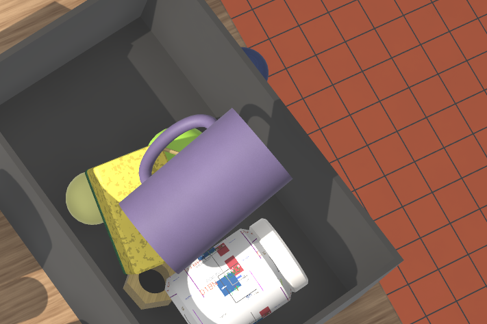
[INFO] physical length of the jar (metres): 0.09
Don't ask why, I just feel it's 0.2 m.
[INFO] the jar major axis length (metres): 0.09
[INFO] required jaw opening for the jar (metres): 0.07
